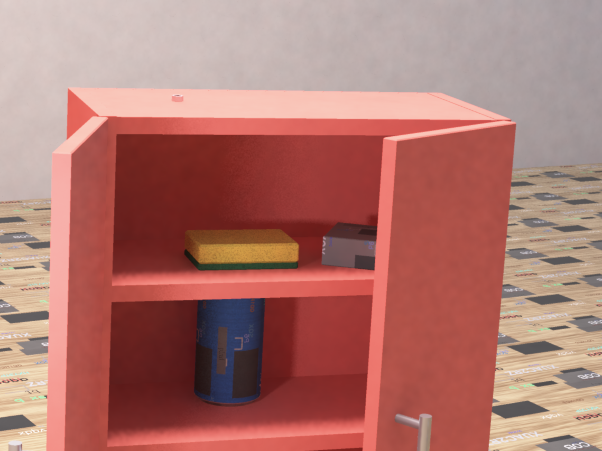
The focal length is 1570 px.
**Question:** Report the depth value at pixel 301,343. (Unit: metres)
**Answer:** 1.63

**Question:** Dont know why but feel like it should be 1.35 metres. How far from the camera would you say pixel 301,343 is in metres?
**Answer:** 1.63

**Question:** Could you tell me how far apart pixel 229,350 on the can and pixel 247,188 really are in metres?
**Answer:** 0.17

